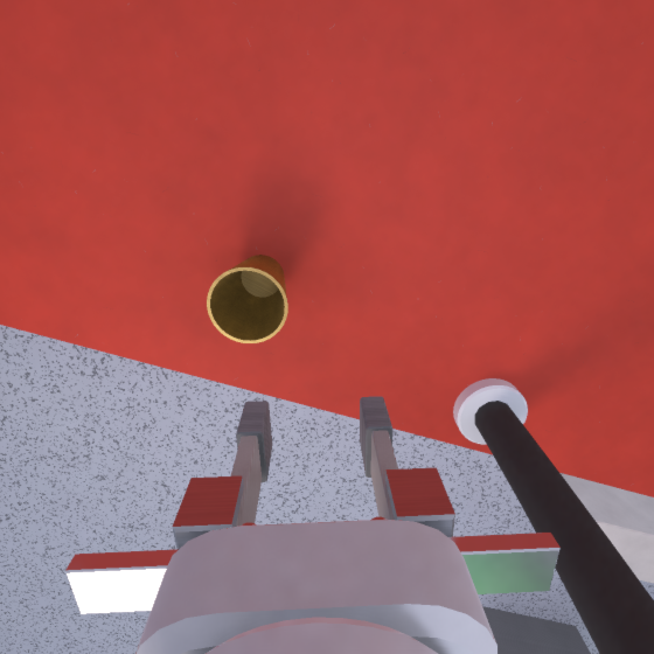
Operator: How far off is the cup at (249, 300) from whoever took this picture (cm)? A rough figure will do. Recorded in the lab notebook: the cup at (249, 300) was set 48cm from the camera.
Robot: 48cm.
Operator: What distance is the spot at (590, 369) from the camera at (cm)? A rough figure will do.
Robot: 55cm.
